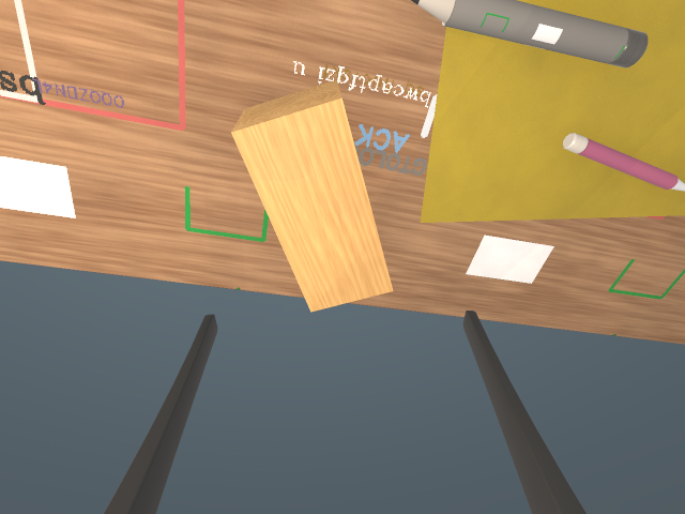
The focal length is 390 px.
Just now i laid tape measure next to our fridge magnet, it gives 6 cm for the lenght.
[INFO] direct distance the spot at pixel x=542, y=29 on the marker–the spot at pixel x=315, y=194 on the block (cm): 13.6
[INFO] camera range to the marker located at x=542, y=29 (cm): 18.8
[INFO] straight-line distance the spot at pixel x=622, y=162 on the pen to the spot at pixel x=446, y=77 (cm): 12.3
